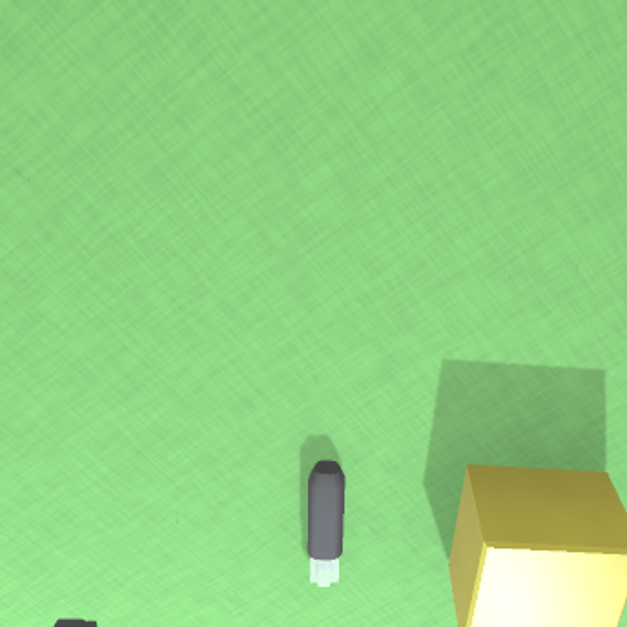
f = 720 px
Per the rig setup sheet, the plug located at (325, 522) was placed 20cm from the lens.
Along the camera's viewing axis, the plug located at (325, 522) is 20cm out.
